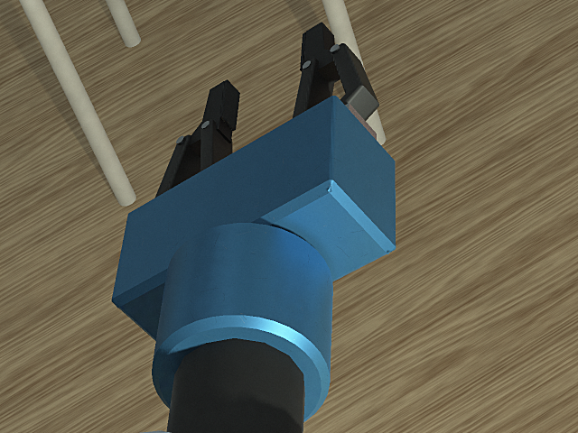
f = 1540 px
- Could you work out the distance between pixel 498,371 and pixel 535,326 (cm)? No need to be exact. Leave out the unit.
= 8
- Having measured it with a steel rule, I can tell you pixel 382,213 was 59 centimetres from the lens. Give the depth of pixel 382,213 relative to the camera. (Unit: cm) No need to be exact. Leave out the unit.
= 59
